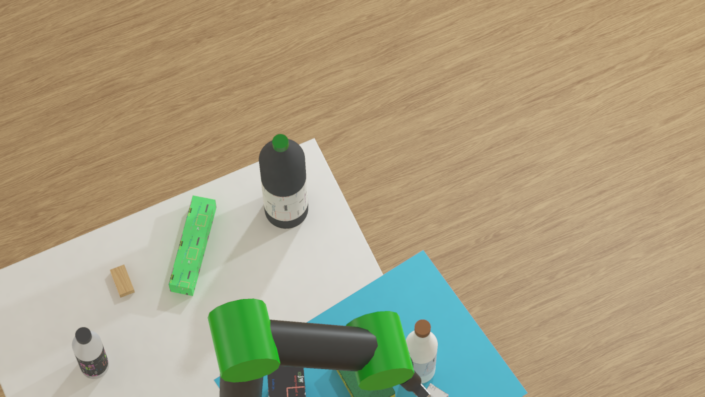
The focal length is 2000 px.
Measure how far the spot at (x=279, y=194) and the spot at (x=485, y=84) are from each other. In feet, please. About 4 feet apart.
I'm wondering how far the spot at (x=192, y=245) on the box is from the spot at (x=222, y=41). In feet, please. Roughly 4 feet in a straight line.
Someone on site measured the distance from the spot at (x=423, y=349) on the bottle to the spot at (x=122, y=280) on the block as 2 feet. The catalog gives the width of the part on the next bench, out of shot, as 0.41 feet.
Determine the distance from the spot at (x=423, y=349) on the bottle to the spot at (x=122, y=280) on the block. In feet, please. That's given as 2 feet.
